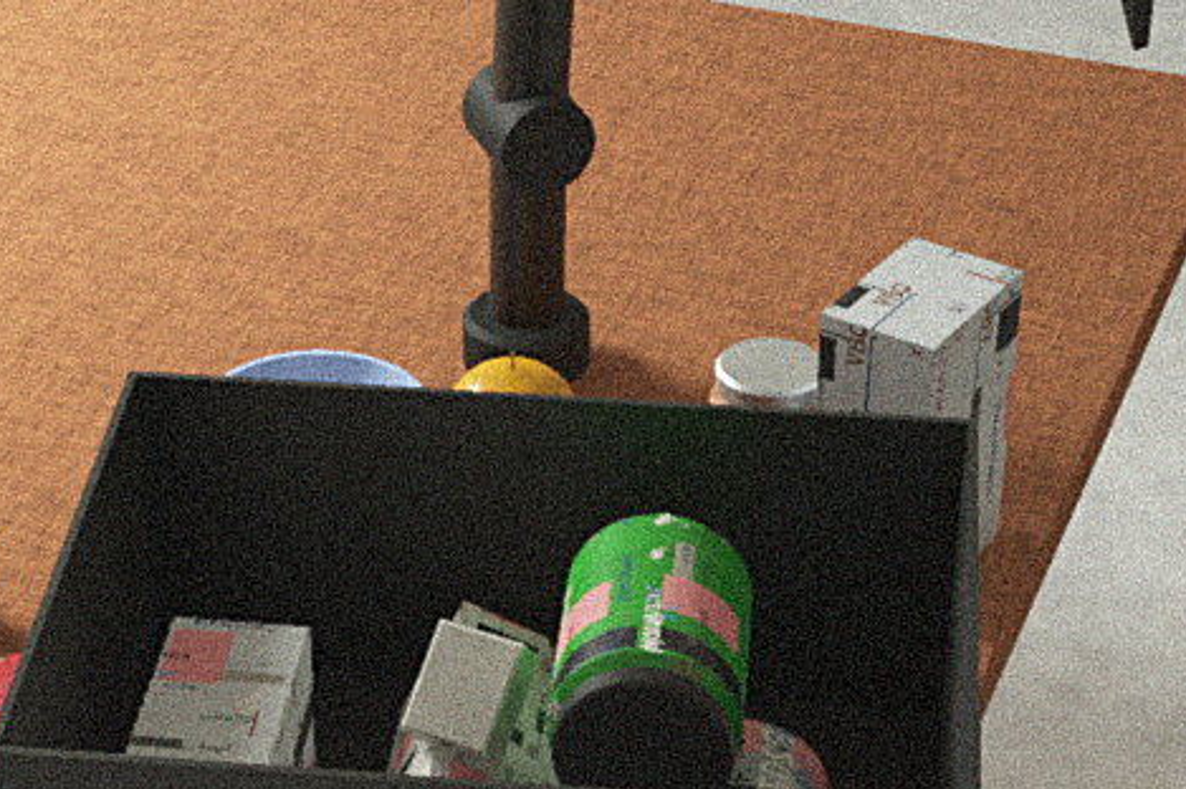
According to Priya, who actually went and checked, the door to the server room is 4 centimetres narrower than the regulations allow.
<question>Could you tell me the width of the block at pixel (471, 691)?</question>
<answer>5 centimetres</answer>
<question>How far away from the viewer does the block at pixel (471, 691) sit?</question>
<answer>151 centimetres</answer>
